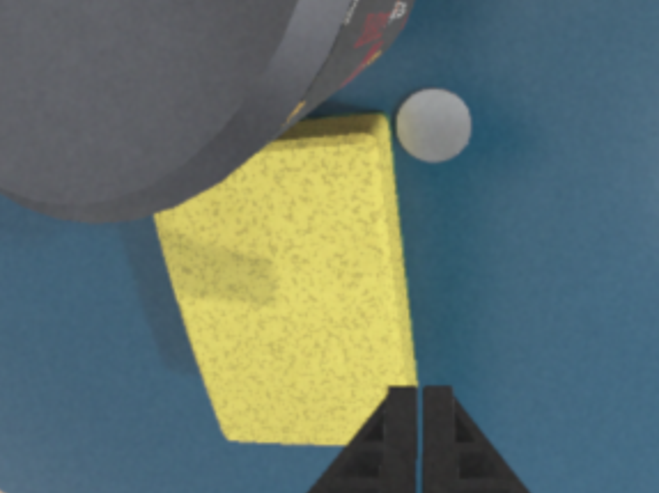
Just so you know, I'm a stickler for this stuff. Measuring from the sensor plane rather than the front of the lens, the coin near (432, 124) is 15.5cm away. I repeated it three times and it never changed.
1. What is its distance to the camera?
15.5cm
